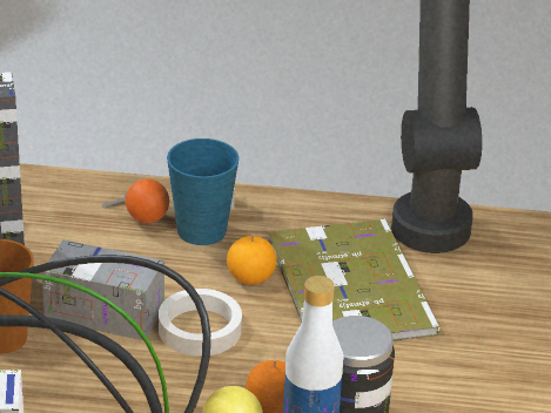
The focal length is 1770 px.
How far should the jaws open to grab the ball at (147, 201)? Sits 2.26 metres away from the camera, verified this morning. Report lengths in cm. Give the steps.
Depth = 226.0 cm (as stated)
Edges: (126, 200), (168, 200)
Span in the image = 168 − 126 = 42 px
True span = depth × span in the image / focal length = 226.0 × 42 / 1770 = 5.4 cm
